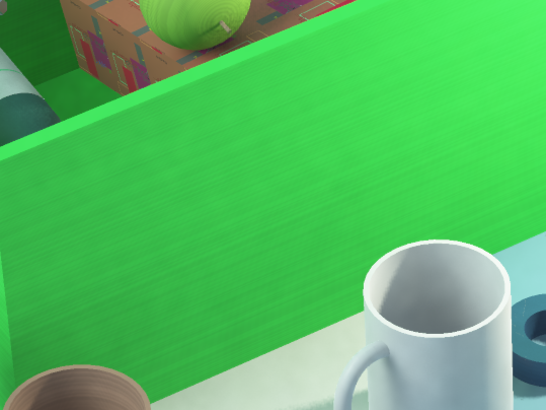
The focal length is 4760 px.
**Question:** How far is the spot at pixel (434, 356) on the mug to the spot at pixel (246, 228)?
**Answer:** 0.5 ft

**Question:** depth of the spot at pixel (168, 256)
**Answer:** 8.8 ft

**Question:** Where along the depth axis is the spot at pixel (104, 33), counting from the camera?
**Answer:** 9.3 ft

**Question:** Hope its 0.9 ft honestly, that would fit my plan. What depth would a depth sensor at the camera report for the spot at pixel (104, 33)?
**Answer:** 9.3 ft

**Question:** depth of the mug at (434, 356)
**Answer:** 8.6 ft

